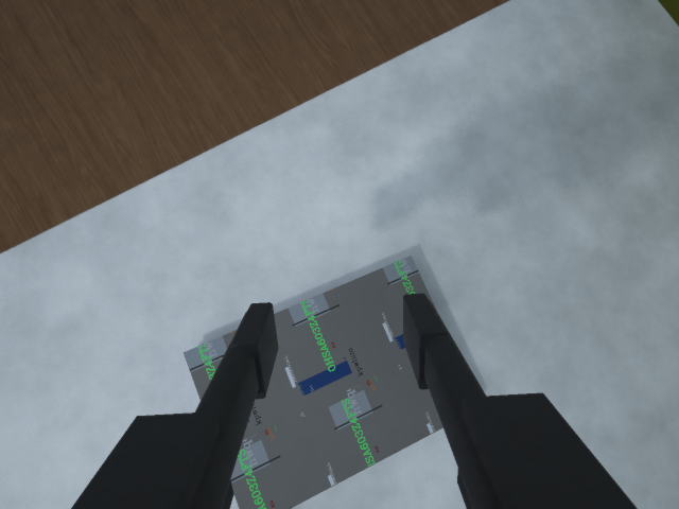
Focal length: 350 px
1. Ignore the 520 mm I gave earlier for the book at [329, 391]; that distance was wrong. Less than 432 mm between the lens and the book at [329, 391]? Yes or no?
yes
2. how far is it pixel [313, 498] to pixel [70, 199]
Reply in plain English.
That's roughly 1321 mm.
